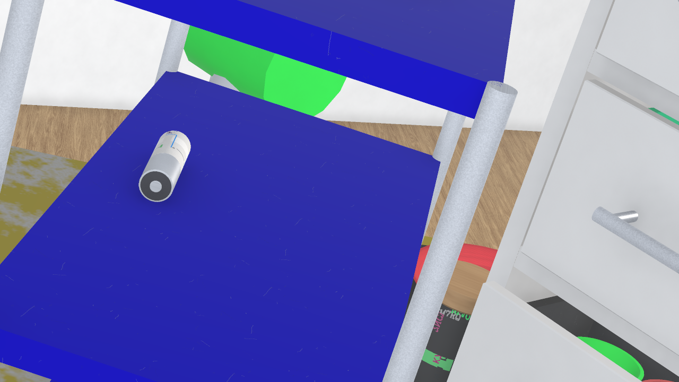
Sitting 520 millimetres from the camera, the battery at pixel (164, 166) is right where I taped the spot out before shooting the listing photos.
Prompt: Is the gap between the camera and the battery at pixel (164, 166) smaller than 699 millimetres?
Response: Yes.

